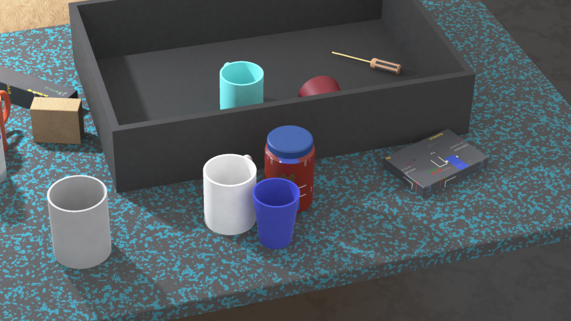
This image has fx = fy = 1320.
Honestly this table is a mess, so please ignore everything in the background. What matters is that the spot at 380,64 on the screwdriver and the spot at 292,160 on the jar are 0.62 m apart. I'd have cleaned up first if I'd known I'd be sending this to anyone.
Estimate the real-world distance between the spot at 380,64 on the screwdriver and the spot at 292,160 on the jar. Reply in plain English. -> Going straight from the spot at 380,64 on the screwdriver to the spot at 292,160 on the jar covers 0.62 m.
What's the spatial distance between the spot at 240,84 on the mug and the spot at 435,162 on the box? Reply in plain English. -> A string stretched from the spot at 240,84 on the mug to the spot at 435,162 on the box would measure 0.47 m.
